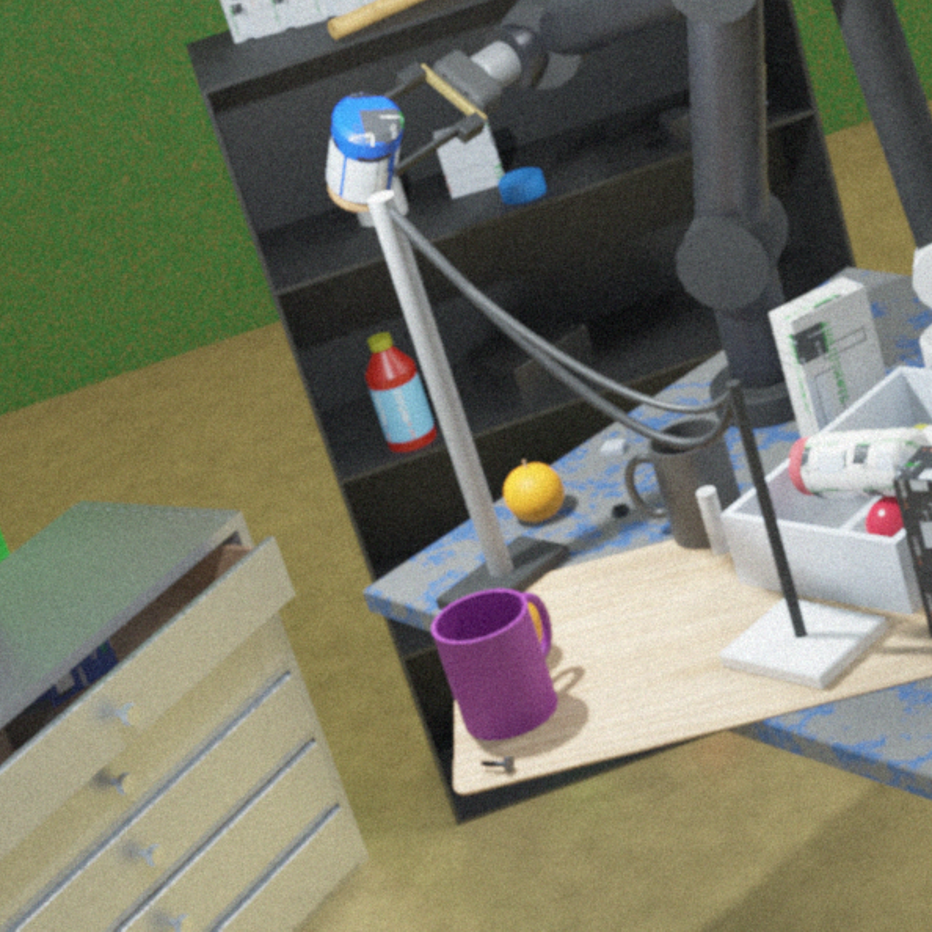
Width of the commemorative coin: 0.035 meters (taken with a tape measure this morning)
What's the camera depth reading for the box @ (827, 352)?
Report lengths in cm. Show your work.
Physical size ≈ 10.0 cm
Endpoints: (783, 368), (877, 343)
Apparent size = √((877 − 783)² + (368 − 343)²) = 97 px
Focal length ≈ 2540 px
Depth = focal length × physical size ÷ apparent size = 2540 × 10.0 ÷ 97 = 261.9 cm
